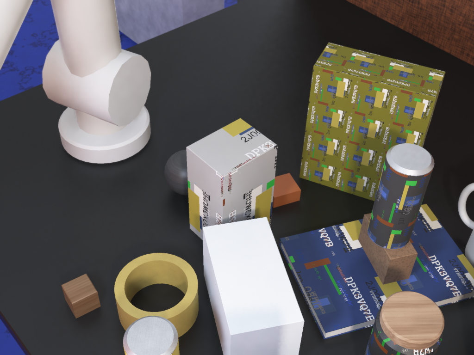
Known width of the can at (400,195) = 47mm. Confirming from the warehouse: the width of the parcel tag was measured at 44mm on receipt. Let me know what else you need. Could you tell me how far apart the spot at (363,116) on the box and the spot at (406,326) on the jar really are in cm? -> 28.9 cm
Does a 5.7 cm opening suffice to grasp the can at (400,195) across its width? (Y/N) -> Y
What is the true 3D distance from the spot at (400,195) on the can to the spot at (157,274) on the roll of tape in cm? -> 29.1 cm
